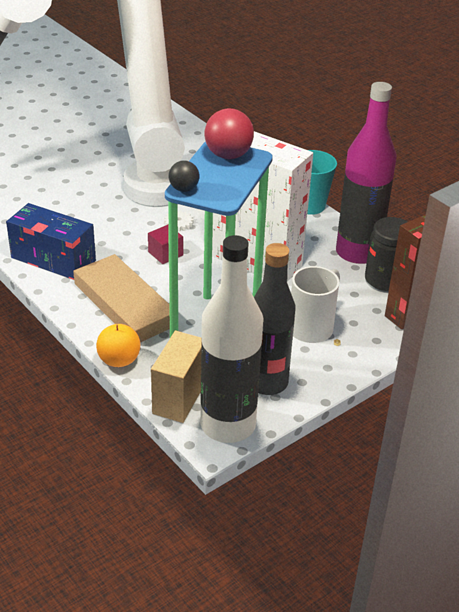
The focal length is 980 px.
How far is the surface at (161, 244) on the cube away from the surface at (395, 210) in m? In the real scene, the surface at (161, 244) on the cube and the surface at (395, 210) are separated by 1.83 m, point to point.
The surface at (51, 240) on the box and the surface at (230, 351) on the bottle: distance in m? A straight line from the surface at (51, 240) on the box to the surface at (230, 351) on the bottle would be 0.46 m long.
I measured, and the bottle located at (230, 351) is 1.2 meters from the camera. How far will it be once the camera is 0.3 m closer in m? It works out to 0.9 m.
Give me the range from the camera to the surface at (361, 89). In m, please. Measured from the camera, the surface at (361, 89) is 3.938 m away.
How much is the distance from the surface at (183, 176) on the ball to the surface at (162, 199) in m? Straight-line distance, the surface at (183, 176) on the ball to the surface at (162, 199): 0.482 m.
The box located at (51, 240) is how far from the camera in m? The box located at (51, 240) sits 1.532 m from the camera.
